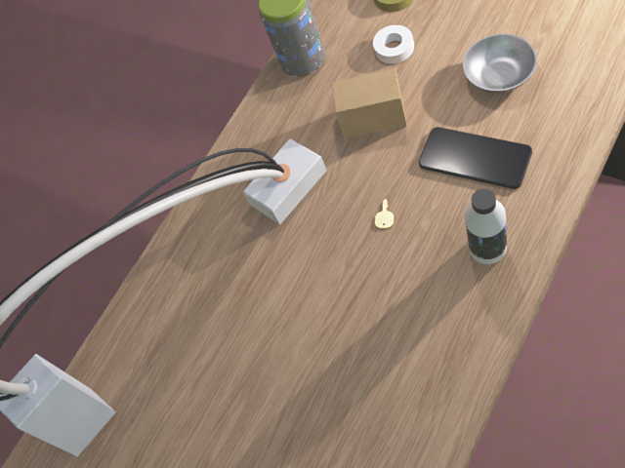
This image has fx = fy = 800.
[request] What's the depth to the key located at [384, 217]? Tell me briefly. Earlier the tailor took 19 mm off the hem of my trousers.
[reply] 1169 mm or so.
